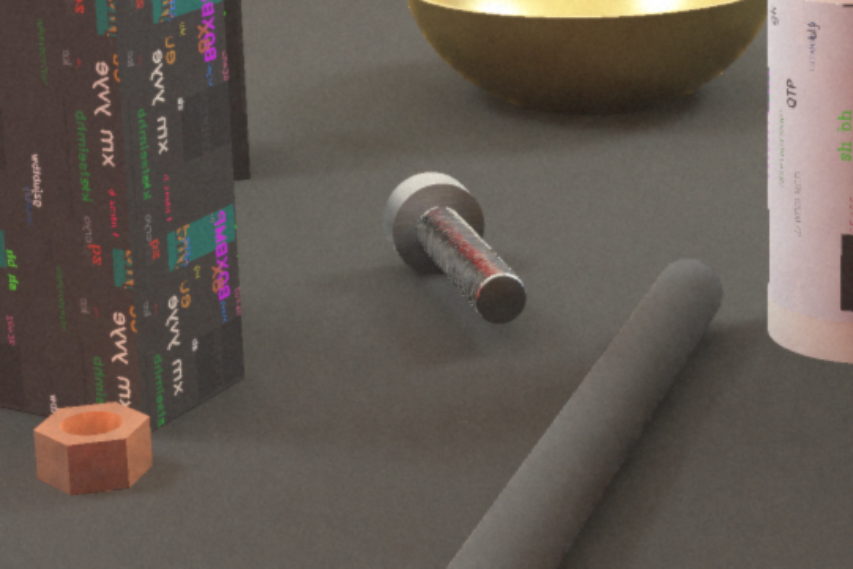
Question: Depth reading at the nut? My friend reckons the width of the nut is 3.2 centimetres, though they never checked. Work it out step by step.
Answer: True size ≈ 3.6 cm
Opposite edges: (36, 455), (151, 442)
Size in the image = √((151 − 36)² + (455 − 442)²) = 116 px
Focal length ≈ 2270 px
Distance from the camera = focal length × true size / size in the image = 2270 × 3.6 / 116 = 70.4 cm
